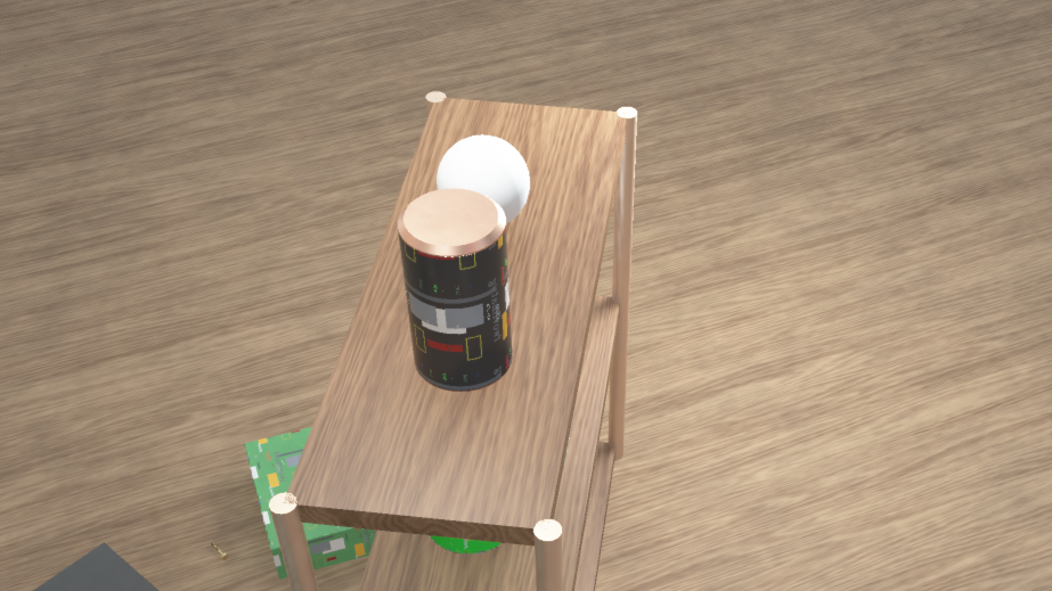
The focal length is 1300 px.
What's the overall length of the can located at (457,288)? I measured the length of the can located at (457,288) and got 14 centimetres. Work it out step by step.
True size ≈ 14.0 cm (given)
There's nothing to calculate: the length is 14.0 cm.
